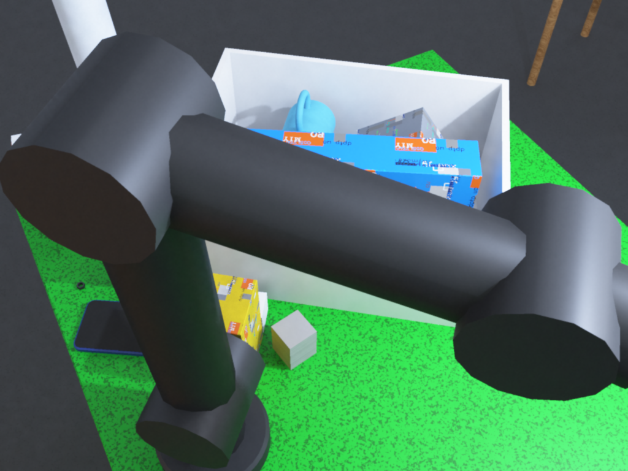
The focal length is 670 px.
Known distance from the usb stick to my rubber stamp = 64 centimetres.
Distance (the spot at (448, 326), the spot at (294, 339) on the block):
21 centimetres
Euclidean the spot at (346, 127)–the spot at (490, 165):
23 centimetres
